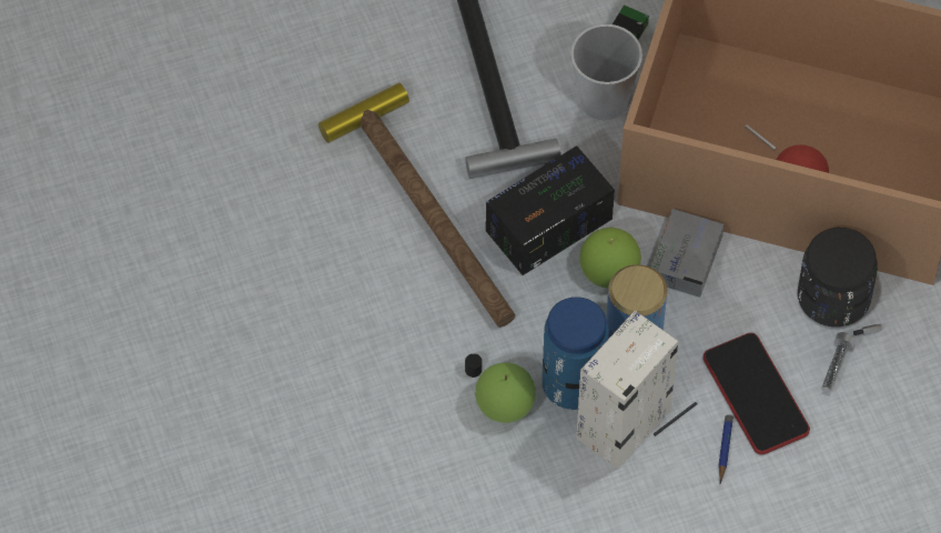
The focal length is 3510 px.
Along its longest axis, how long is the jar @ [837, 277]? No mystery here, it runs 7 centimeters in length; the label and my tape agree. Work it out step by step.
Actual size ≈ 7.0 cm (given)
No estimate is needed, so the answer is 7.0 cm.
